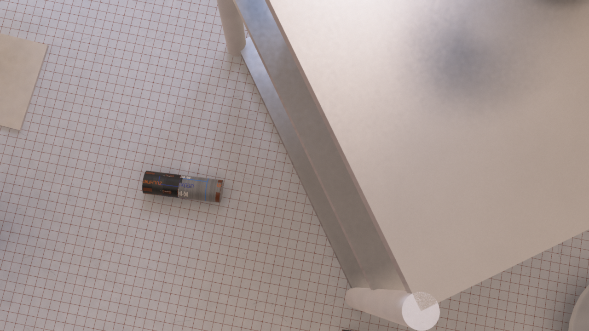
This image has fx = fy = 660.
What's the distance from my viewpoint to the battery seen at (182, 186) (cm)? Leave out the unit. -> 58.4
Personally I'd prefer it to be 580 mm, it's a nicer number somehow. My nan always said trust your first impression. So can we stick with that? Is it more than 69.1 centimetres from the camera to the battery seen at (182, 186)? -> No
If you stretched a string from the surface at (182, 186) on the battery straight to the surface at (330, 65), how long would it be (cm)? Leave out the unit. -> 28.2
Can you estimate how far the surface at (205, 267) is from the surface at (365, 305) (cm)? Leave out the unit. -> 18.9
